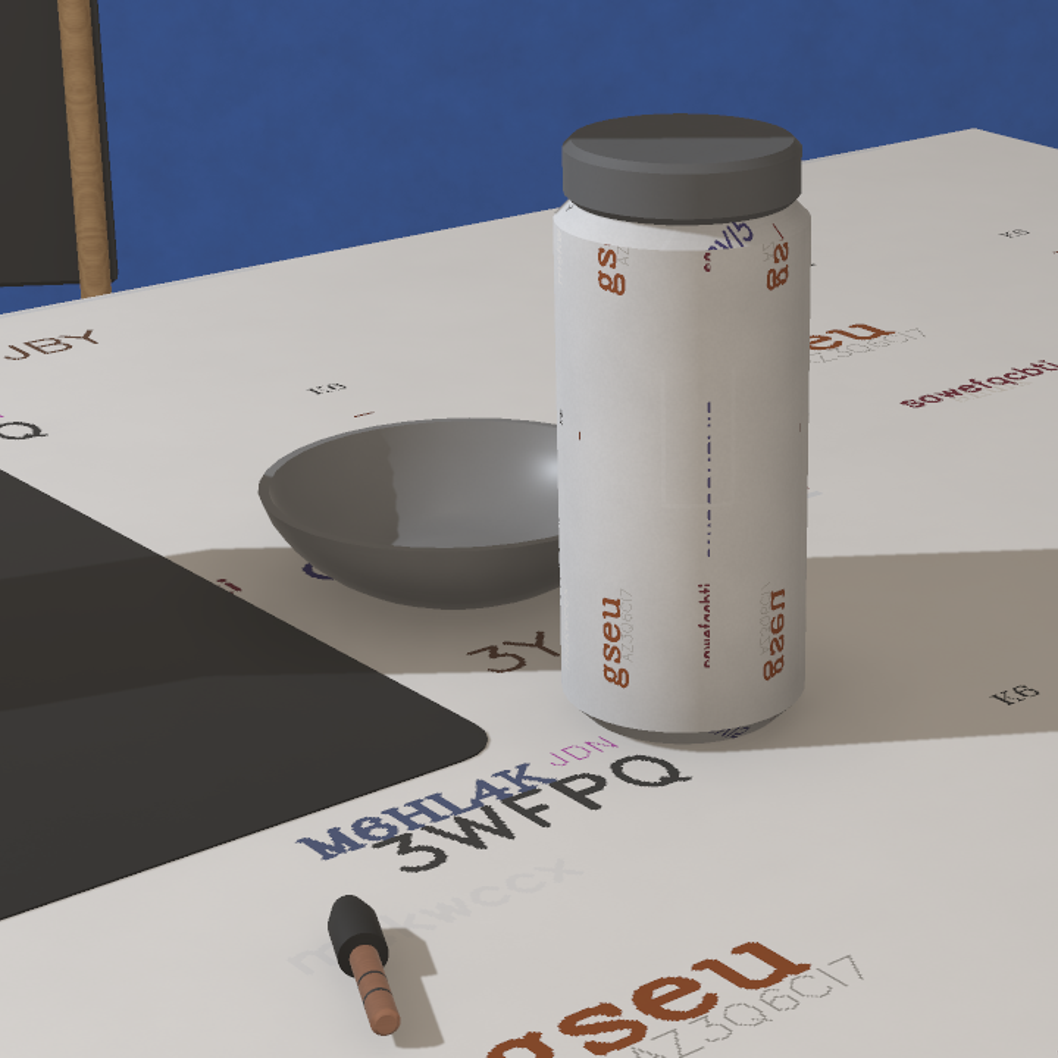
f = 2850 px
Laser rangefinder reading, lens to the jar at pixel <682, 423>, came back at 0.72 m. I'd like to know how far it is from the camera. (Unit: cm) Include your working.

Depth = 72.0 cm (given)
Answer: 72.0 cm
